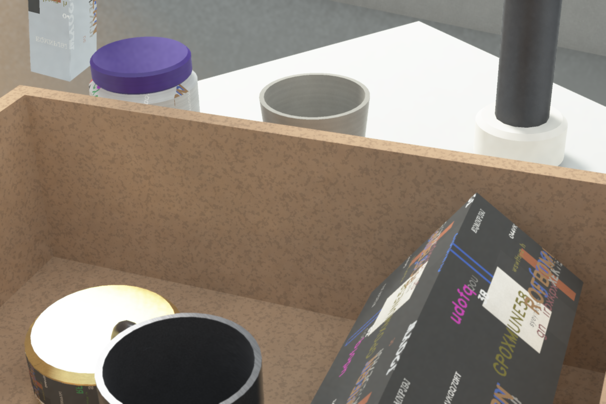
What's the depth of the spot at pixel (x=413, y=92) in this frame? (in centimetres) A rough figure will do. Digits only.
89
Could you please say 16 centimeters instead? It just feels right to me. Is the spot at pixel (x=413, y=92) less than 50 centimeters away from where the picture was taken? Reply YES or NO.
NO
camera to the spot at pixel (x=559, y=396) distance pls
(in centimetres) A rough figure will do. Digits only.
55
